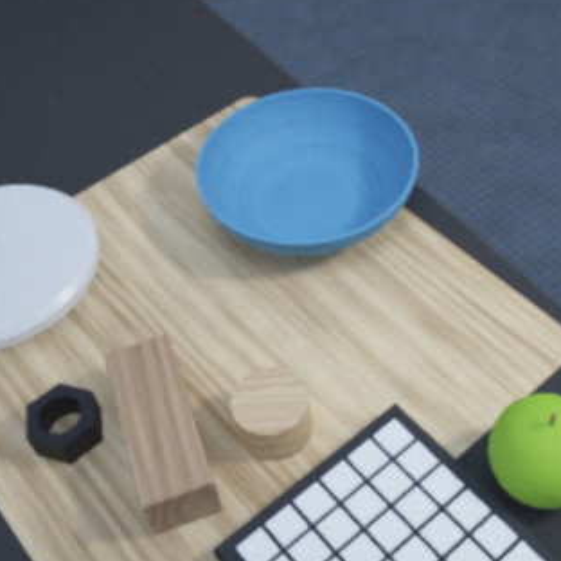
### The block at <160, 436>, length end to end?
Somewhere around 106 millimeters.

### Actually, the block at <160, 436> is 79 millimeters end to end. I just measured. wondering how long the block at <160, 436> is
79 millimeters.

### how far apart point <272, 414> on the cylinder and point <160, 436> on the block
I get 46 millimeters.

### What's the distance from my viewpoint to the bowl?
485 millimeters from the camera.

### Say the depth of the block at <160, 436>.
358 millimeters from the camera.

